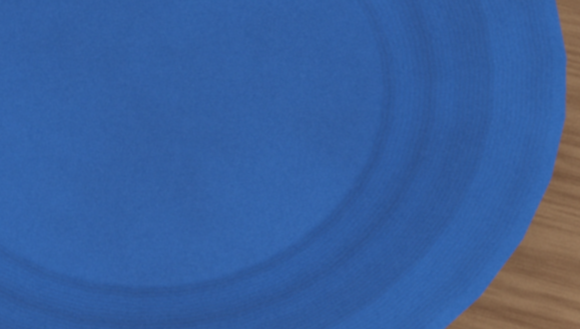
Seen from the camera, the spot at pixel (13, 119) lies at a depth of 14 inches.
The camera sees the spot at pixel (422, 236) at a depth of 14 inches.
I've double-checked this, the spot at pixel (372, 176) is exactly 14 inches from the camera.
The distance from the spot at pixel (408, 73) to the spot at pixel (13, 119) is 4 inches.
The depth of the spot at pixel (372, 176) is 14 inches.
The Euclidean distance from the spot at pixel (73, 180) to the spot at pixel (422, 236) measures 3 inches.
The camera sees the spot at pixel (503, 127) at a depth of 14 inches.
